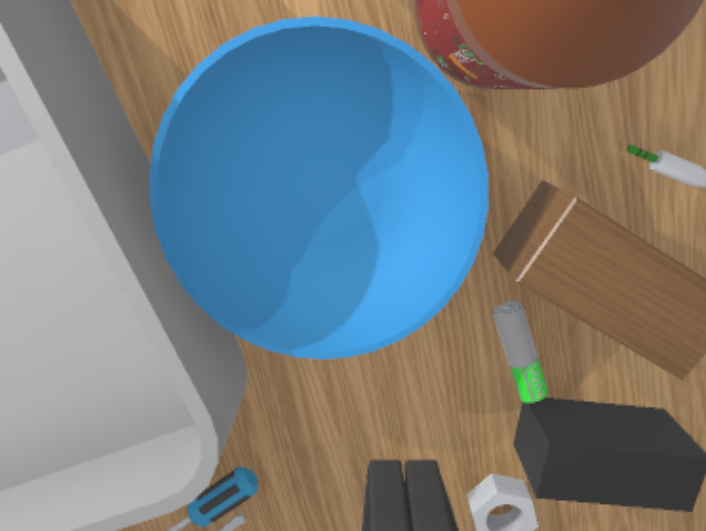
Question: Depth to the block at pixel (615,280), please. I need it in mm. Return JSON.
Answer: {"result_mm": 243}

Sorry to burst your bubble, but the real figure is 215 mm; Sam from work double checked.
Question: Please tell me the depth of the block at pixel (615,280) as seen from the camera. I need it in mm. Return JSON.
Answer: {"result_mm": 215}

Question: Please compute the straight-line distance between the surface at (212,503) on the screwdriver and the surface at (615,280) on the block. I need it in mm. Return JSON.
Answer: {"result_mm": 198}

